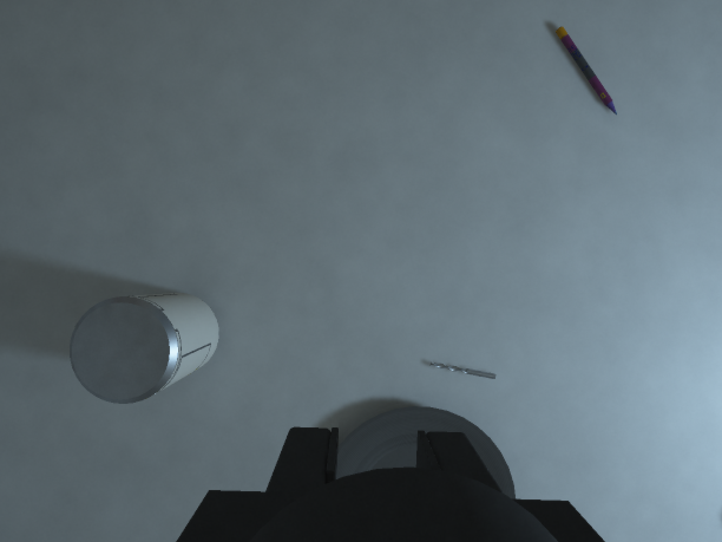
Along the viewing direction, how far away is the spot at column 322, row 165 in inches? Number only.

17

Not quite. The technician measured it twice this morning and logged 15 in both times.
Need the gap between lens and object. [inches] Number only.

15

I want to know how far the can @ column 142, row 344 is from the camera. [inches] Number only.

11

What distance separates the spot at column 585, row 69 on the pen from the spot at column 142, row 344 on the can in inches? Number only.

15.5

